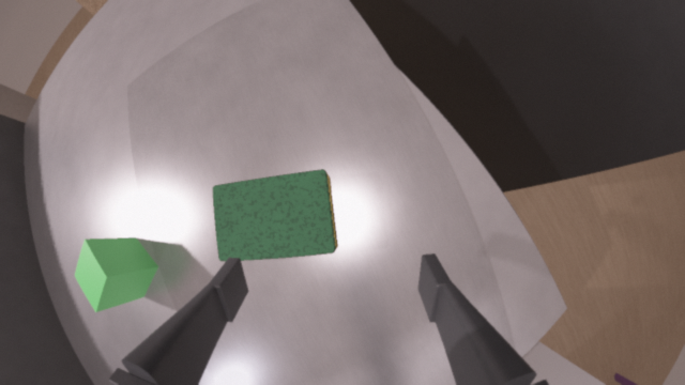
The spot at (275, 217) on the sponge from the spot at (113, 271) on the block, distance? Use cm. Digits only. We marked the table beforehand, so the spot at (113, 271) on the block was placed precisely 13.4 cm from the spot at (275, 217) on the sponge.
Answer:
13.4
